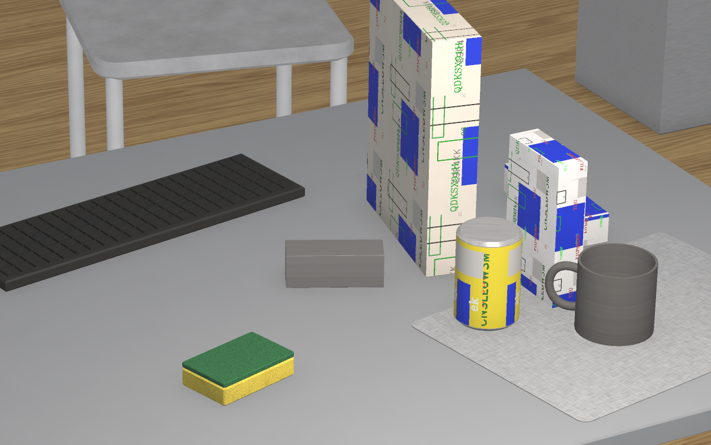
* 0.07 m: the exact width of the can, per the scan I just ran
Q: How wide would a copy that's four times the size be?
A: 0.28 m
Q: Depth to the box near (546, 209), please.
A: 3.06 m
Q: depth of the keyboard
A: 3.25 m
